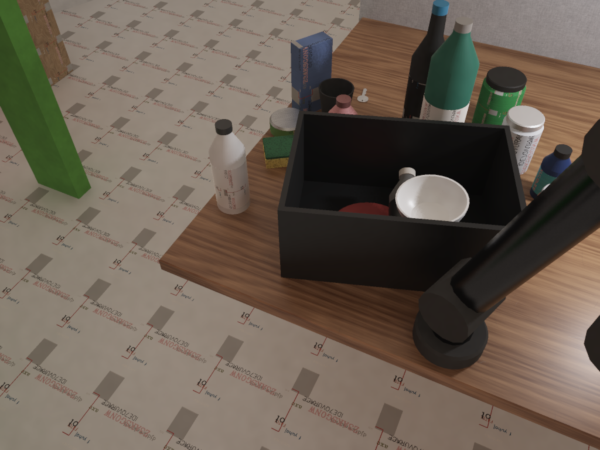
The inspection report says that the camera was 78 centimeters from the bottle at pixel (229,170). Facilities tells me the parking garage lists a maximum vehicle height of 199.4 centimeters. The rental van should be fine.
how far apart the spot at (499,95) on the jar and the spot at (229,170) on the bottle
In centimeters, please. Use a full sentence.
A string stretched from the spot at (499,95) on the jar to the spot at (229,170) on the bottle would measure 47.3 cm.
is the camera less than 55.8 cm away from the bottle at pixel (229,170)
No
